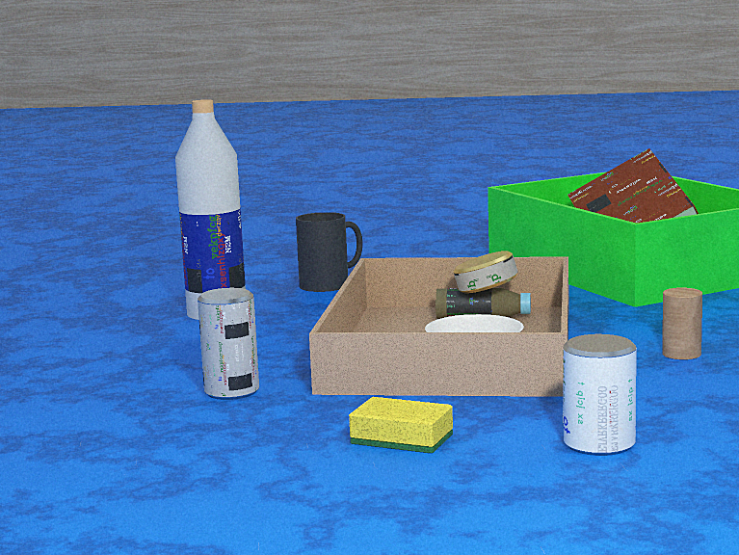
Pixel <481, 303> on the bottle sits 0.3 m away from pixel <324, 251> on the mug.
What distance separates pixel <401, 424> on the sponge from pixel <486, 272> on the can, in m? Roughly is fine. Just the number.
0.4
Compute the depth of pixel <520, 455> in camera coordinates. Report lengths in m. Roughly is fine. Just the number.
1.3
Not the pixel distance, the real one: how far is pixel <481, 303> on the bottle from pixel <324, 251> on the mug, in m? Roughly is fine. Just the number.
0.3
